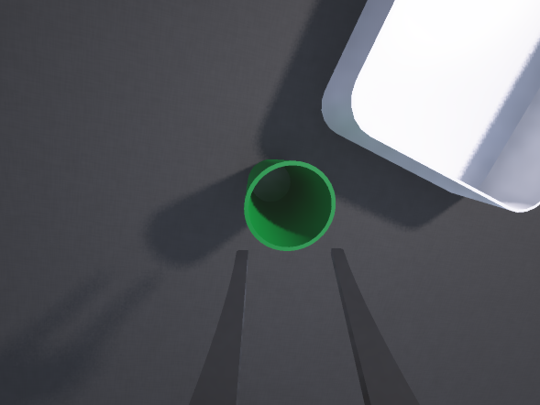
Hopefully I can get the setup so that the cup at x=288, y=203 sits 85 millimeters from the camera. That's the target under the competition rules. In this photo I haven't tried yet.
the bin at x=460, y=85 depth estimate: 296 millimeters
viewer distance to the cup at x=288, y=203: 279 millimeters
